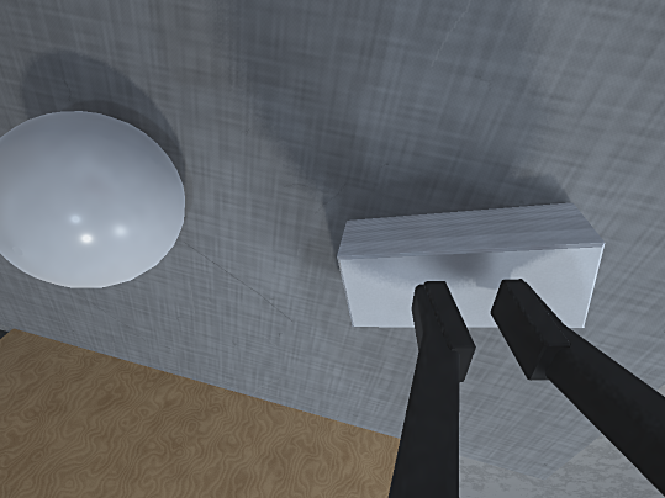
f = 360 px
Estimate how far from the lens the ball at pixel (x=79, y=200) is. roughly 0.106 m
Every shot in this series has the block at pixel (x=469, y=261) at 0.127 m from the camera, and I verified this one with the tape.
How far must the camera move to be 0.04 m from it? 0.087 m
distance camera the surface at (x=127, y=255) roughly 0.121 m
